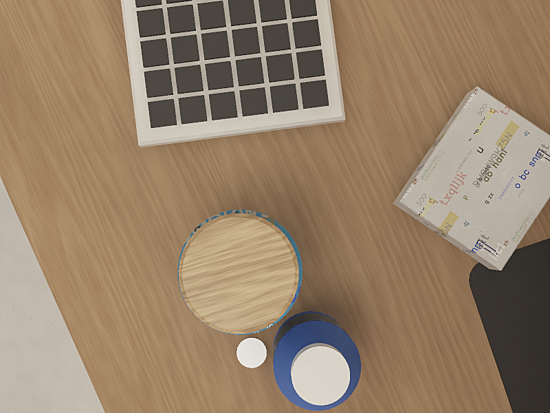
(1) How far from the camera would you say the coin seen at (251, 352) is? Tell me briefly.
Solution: About 512 millimetres.
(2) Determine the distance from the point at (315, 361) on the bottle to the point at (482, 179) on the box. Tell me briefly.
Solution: 159 millimetres or so.
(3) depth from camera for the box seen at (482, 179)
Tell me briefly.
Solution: 490 millimetres from the camera.
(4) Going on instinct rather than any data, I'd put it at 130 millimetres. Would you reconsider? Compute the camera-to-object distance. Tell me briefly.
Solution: 490 millimetres from the camera.
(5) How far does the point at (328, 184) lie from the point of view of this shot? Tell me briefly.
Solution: 518 millimetres, roughly.
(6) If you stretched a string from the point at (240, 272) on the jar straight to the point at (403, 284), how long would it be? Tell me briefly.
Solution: About 164 millimetres, straight-line.
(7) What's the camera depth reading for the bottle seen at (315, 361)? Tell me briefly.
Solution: Maybe 417 millimetres.
